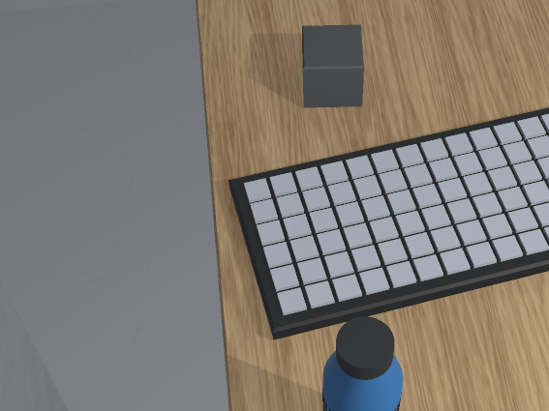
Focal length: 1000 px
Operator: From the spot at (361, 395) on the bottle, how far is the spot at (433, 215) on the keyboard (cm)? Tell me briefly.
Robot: Around 20.7 cm, point to point.
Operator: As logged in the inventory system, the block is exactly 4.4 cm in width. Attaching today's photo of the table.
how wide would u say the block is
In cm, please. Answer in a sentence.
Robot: It's 4.4 cm.
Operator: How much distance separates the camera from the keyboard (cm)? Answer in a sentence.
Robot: The depth is 69.1 cm.
